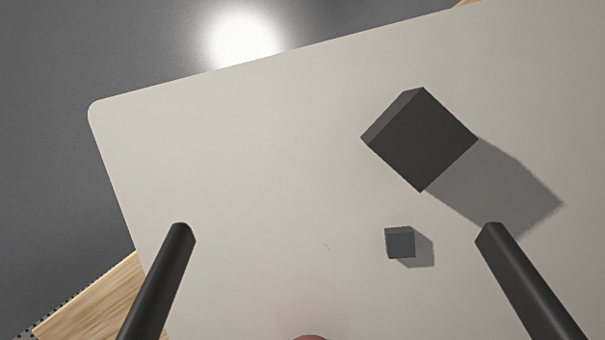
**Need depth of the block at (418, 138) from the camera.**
13.8 cm

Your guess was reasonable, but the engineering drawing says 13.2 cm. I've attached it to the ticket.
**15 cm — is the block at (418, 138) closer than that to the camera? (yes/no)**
yes

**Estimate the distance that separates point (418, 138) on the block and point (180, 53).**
97.5 cm

